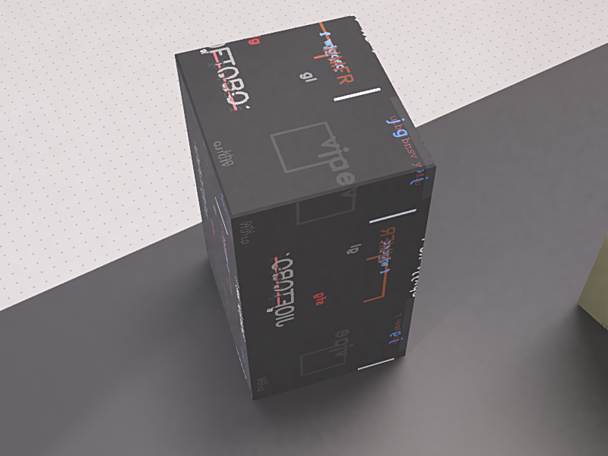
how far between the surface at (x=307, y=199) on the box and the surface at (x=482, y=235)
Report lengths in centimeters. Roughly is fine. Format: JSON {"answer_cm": 17}
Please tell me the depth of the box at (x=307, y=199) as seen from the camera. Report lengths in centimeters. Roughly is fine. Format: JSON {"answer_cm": 28}
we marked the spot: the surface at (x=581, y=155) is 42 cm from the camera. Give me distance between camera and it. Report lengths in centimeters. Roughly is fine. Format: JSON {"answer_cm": 42}
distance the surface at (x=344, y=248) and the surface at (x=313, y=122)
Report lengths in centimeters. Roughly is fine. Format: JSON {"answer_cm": 4}
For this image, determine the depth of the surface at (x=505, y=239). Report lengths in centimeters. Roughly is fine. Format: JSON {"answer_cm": 39}
